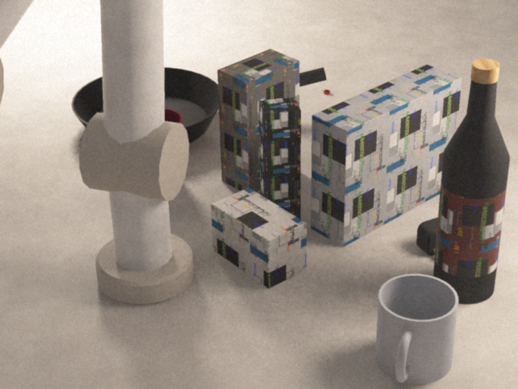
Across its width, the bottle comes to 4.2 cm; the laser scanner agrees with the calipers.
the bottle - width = 4.2 cm
